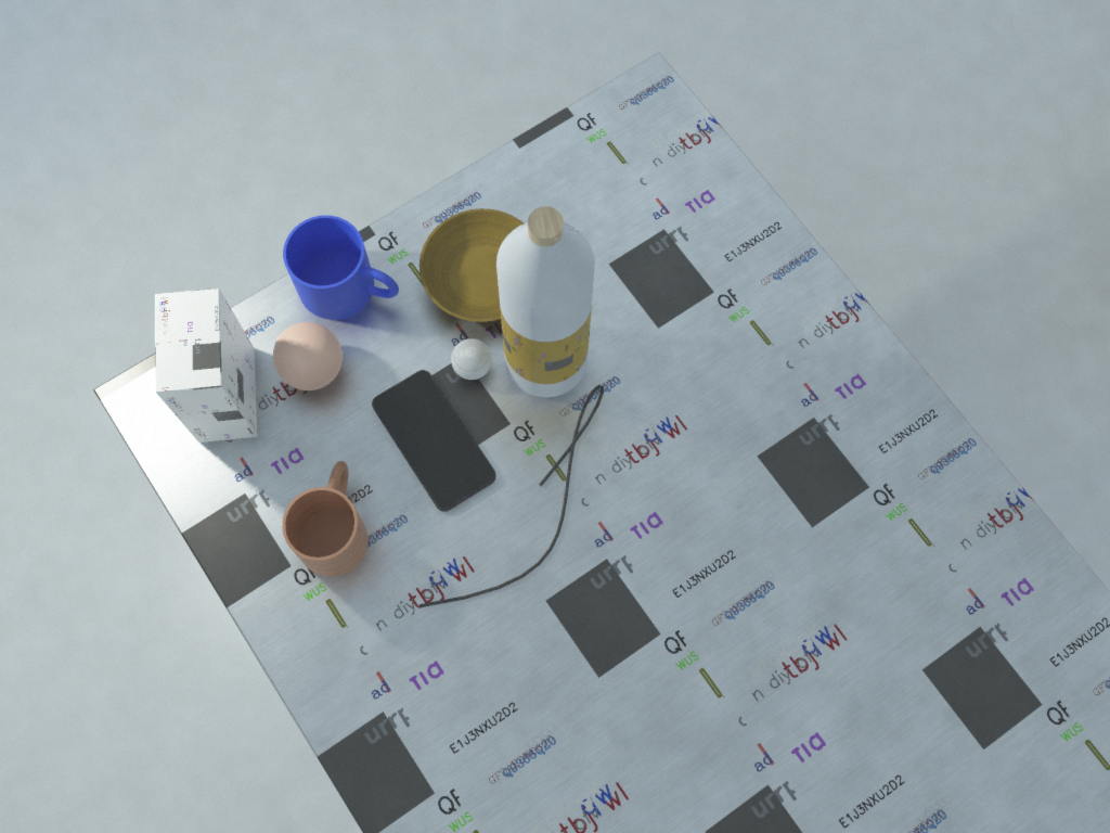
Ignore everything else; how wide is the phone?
Roughly 6.9 cm
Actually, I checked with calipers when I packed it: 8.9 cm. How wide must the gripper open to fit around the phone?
8.9 cm
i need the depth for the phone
Roughly 168.2 cm
